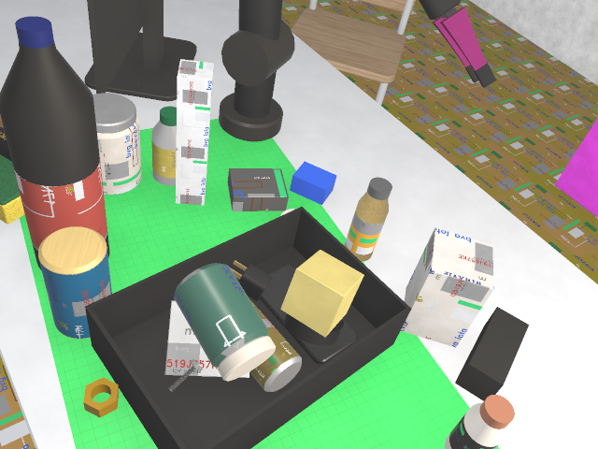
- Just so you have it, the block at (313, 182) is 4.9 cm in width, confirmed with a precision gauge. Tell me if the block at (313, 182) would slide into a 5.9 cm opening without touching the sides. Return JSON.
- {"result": true}
